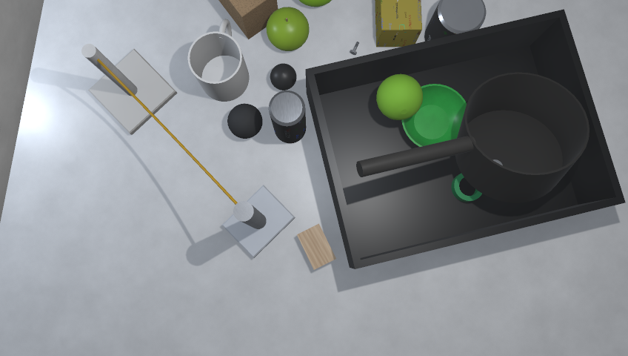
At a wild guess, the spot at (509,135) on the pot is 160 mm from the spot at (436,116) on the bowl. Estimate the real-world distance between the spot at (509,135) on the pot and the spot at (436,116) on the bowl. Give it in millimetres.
122 mm
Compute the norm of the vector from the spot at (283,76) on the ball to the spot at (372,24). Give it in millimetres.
190 mm
